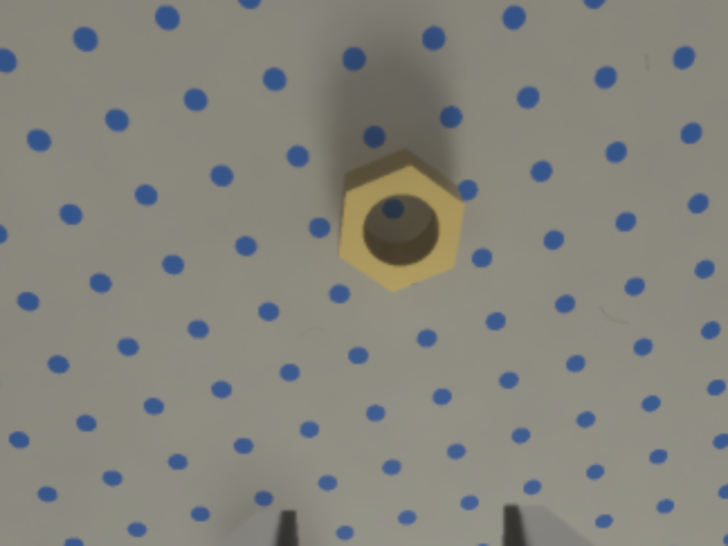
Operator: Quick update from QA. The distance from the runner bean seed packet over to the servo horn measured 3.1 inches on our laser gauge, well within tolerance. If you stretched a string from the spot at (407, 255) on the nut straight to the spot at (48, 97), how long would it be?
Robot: about 4.1 inches
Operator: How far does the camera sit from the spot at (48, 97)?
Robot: about 9.3 inches
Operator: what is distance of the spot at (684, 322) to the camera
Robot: about 10.6 inches
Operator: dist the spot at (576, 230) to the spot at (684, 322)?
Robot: about 1.9 inches
